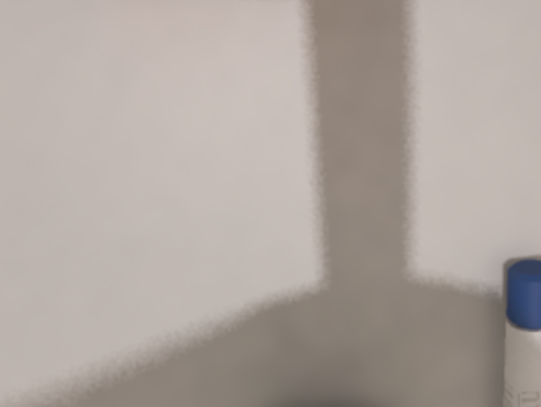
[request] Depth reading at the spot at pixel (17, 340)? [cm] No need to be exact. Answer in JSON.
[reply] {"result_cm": 12}
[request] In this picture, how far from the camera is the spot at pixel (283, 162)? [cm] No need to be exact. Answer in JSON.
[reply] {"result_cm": 11}
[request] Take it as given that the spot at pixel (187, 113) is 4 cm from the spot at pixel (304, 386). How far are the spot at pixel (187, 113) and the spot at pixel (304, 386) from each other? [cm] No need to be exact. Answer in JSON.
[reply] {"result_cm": 4}
